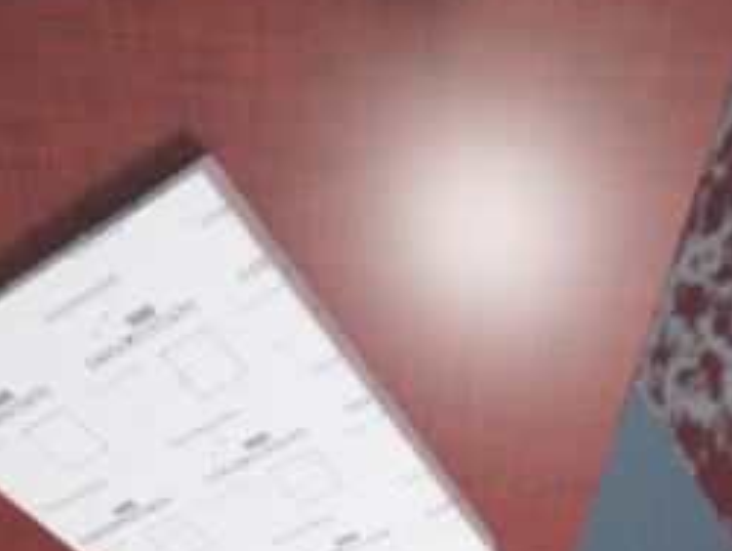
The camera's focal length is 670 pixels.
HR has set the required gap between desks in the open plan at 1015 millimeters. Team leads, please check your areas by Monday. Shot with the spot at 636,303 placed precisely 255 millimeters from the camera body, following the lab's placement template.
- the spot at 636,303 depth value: 255 millimeters.
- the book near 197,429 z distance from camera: 251 millimeters.
